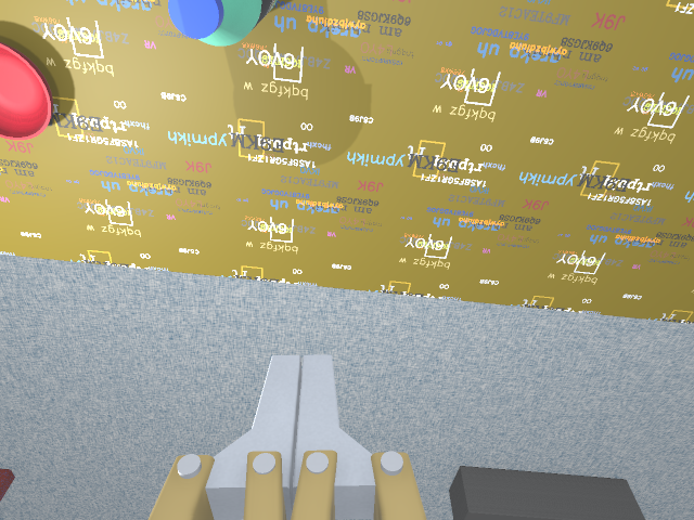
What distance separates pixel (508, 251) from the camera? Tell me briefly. About 581 mm.
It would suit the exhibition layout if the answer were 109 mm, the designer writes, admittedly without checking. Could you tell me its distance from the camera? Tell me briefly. I'd estimate 581 mm.
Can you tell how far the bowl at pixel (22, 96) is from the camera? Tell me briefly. Around 477 mm.
